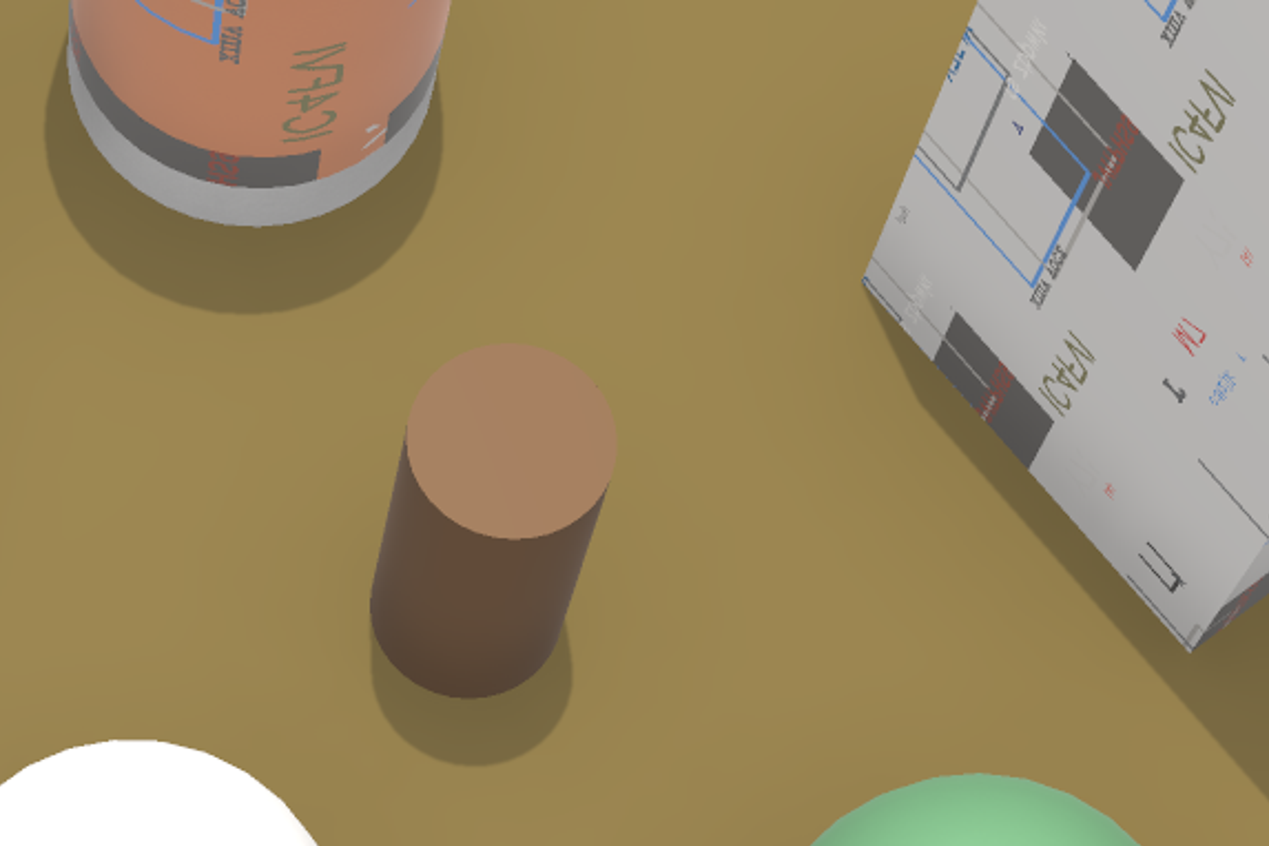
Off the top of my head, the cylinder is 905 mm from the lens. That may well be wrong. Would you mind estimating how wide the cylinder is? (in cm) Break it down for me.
Depth ≈ 75.4 cm
Endpoints: (392, 493), (586, 548)
Size in the image = sqrt((586 - 392)^2 + (548 - 493)^2) = 202 px
Focal length ≈ 4980 px
Actual size = depth * size in the image / focal length = 75.4 * 202 / 4980 = 3.1 cm
